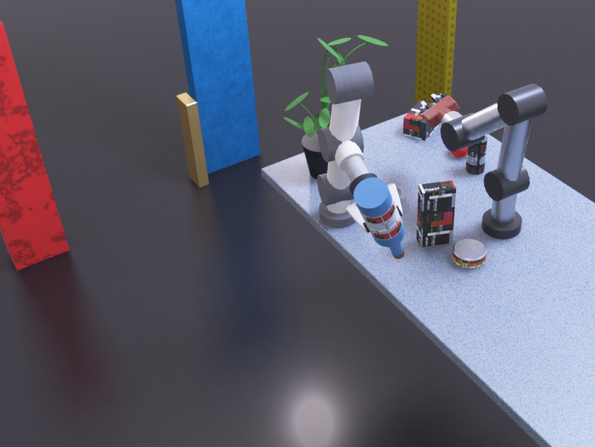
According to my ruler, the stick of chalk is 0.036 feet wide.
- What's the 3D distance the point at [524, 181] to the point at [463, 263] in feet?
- From the point at [524, 181] to the point at [463, 263] it is 0.8 feet.
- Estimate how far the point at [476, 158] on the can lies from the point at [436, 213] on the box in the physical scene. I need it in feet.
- Measured point to point, the point at [436, 213] on the box and the point at [476, 158] on the can are 1.1 feet apart.
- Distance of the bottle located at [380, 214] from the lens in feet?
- The depth of the bottle located at [380, 214] is 5.9 feet.
